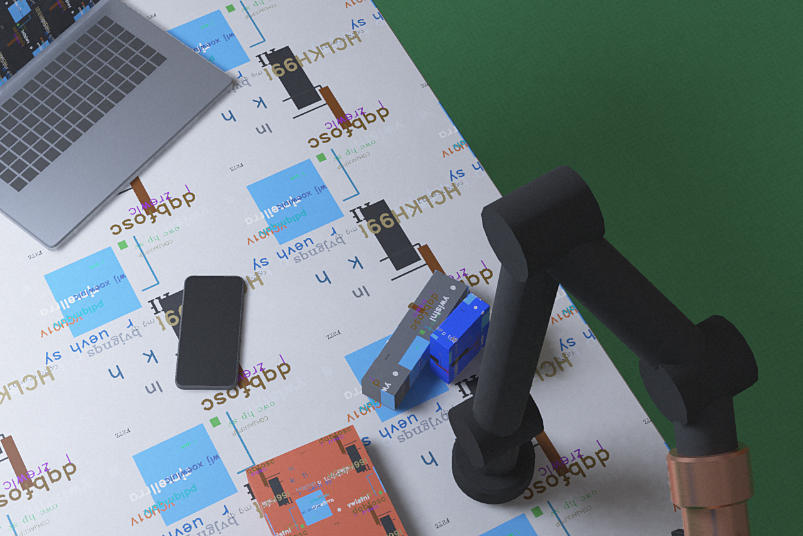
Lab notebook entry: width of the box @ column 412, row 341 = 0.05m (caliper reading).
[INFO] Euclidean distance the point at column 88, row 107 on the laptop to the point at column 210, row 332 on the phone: 0.4m
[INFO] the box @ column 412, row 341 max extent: 0.19m
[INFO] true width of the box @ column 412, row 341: 0.05m
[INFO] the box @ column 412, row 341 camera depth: 2.23m
